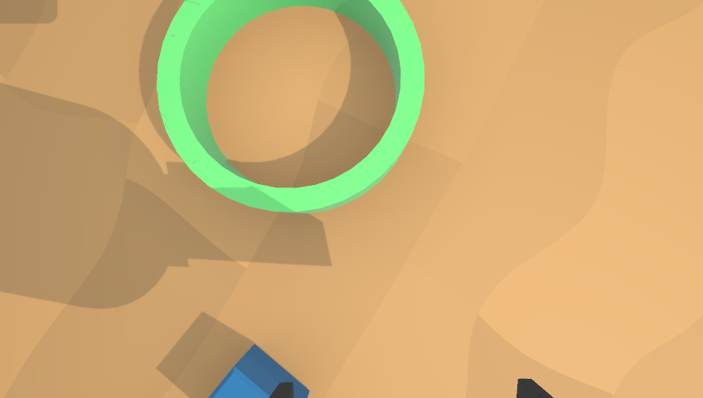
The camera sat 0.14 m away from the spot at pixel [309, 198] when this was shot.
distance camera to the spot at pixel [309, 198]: 0.14 m.
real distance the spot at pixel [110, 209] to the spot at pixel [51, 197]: 0.025 m.
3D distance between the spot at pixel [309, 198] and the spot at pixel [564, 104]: 0.106 m.
